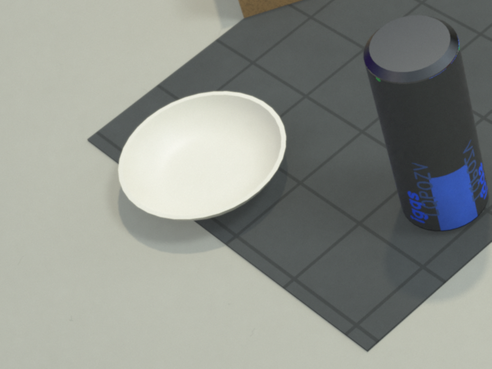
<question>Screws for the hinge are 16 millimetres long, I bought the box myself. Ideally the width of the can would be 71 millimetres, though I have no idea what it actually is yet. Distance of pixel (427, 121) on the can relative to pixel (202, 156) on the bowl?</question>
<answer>205 millimetres</answer>
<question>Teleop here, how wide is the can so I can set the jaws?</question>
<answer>52 millimetres</answer>
